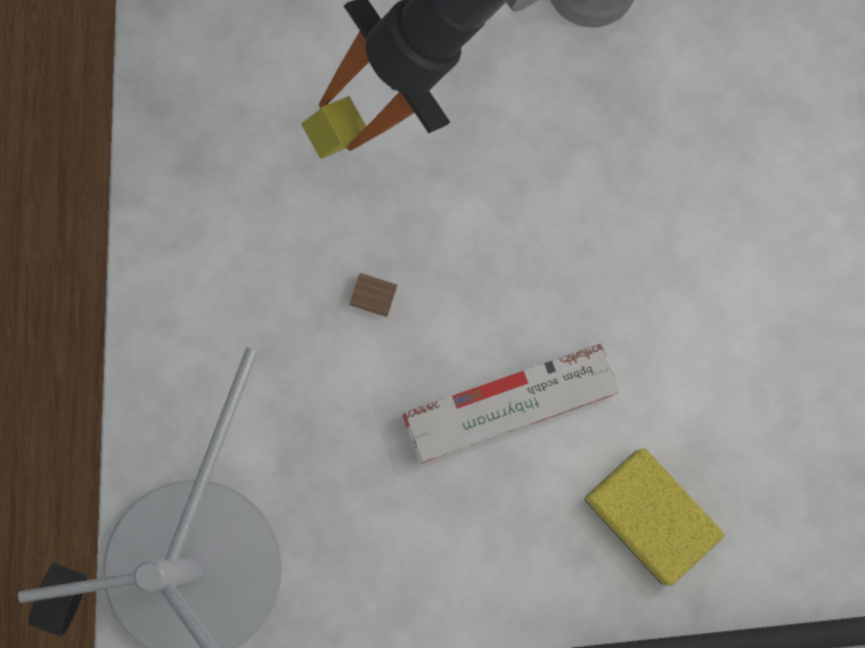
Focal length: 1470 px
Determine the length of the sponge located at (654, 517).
106 mm
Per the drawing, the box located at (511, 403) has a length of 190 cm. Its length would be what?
Roughly 190 mm. The 190 cm figure must have the wrong number or unit.
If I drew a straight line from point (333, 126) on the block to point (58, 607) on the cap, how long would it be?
435 mm
